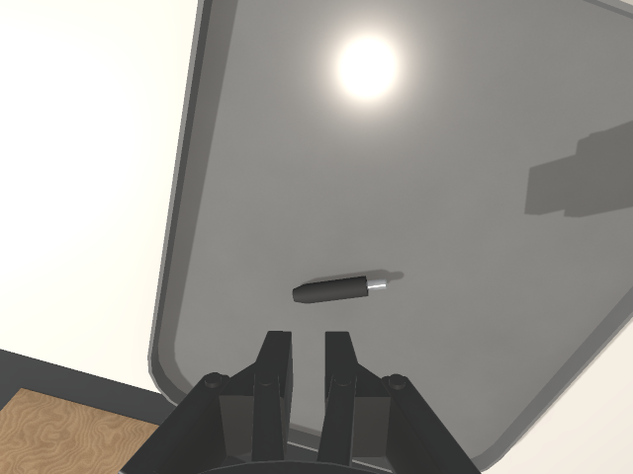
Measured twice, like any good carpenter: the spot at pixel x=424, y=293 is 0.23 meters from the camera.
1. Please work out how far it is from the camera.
0.23 meters
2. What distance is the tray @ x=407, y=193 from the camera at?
Roughly 0.202 meters
